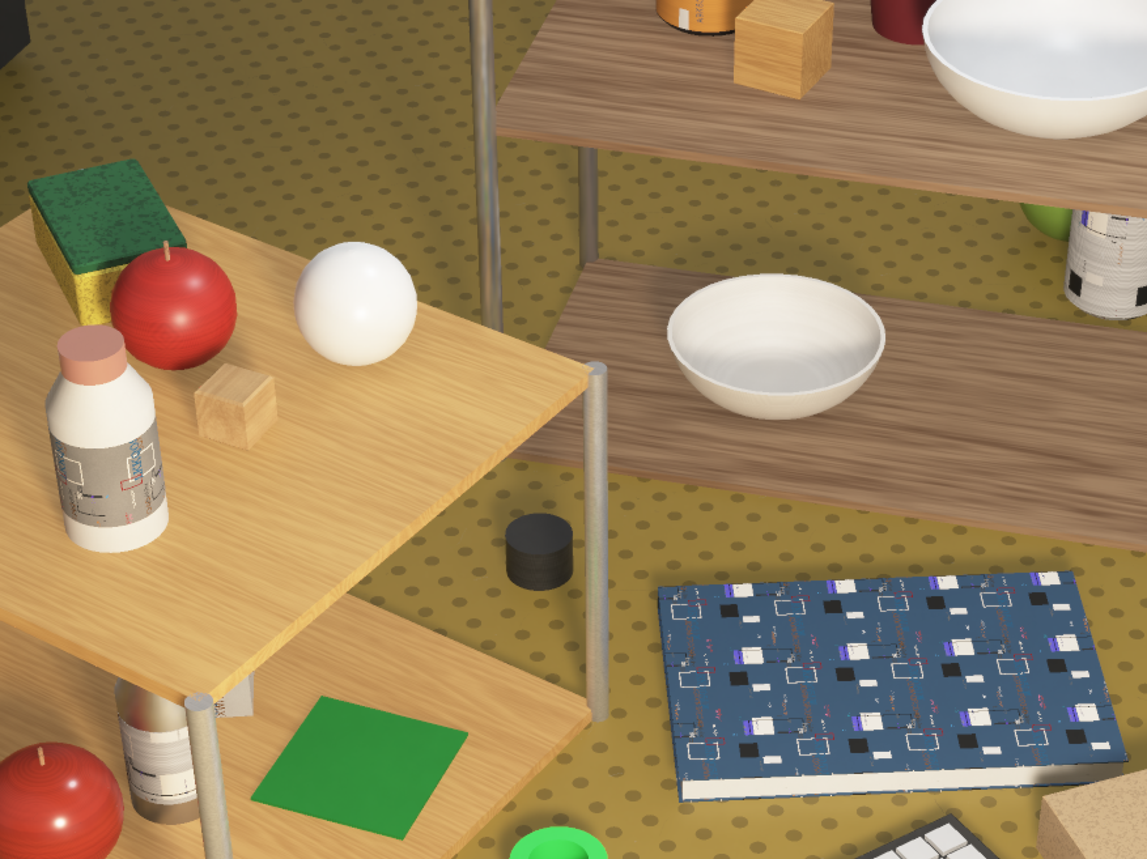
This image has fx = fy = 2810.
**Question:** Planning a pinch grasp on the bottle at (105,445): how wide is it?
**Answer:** Roughly 0.05 m.

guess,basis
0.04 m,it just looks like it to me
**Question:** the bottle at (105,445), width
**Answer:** Roughly 0.05 m.

